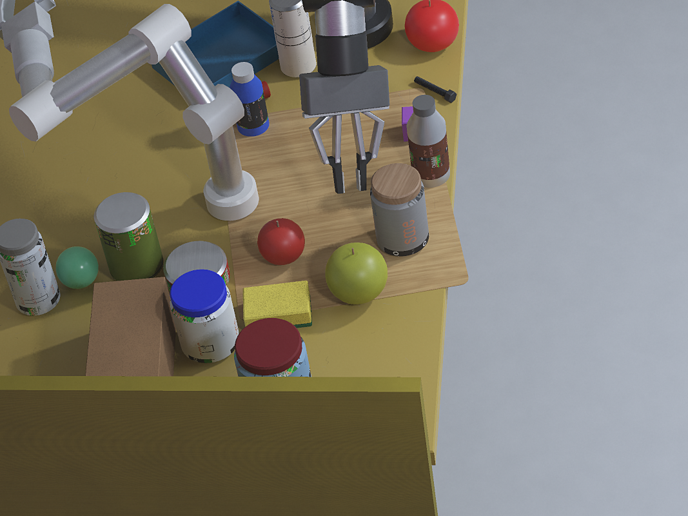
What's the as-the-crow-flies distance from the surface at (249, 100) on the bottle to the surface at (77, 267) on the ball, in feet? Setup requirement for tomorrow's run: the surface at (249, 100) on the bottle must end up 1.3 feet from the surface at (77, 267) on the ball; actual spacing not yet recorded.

In the real scene, the surface at (249, 100) on the bottle and the surface at (77, 267) on the ball are separated by 1.2 feet, point to point.

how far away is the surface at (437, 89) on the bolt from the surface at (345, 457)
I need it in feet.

The 3D distance between the surface at (437, 89) on the bolt and the surface at (345, 457) comes to 2.5 feet.

